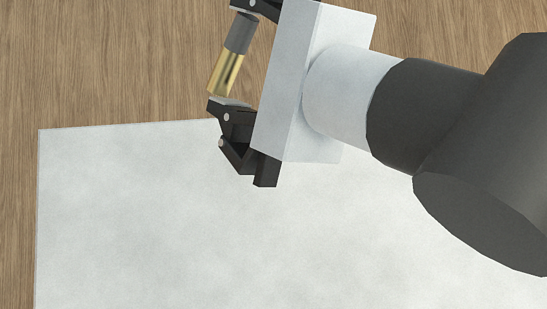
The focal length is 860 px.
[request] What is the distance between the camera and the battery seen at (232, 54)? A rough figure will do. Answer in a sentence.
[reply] The camera is separated from the battery seen at (232, 54) by 49 centimetres.
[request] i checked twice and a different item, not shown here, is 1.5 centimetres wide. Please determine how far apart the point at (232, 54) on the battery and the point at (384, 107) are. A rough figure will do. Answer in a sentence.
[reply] The segment joining the point at (232, 54) on the battery and the point at (384, 107) has a length of 14 centimetres.
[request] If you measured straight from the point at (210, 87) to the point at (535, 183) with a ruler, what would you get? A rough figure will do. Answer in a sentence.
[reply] A straight line from the point at (210, 87) to the point at (535, 183) would be 23 centimetres long.
